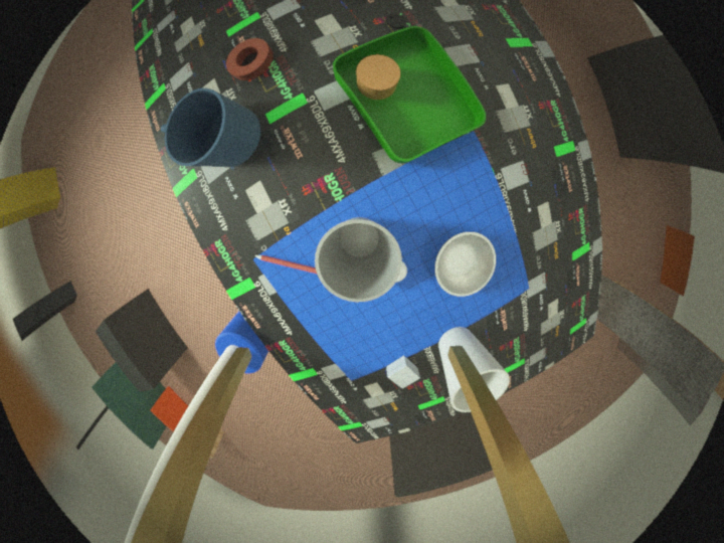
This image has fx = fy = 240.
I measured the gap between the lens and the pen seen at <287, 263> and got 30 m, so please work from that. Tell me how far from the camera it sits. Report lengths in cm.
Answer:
30 m can't be right. It looks like about 29.9 cm.
